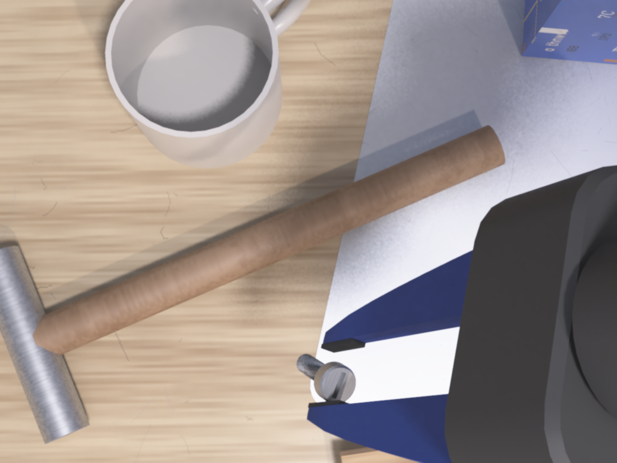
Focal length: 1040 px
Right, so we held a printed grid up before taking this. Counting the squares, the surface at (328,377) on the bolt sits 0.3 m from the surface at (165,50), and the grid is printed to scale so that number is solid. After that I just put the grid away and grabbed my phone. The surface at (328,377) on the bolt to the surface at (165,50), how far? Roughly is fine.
0.3 m
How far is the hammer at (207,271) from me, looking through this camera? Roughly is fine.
0.59 m
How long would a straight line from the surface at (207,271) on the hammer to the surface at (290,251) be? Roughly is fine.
0.05 m
